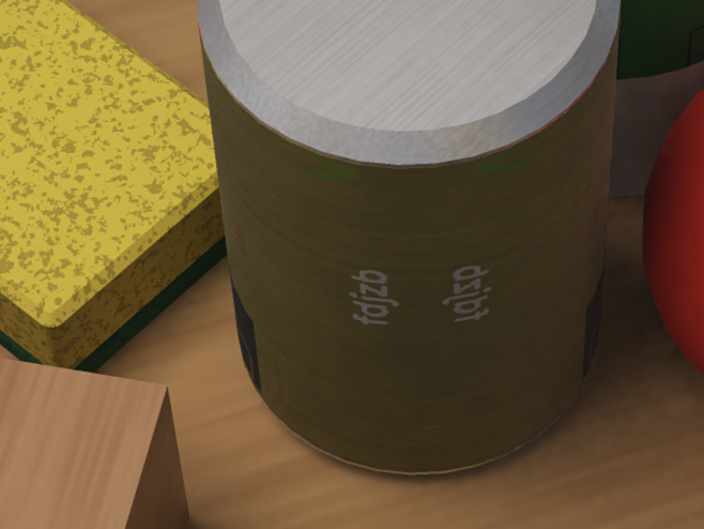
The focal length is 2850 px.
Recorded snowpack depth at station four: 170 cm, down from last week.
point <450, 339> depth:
52 cm
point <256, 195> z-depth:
51 cm
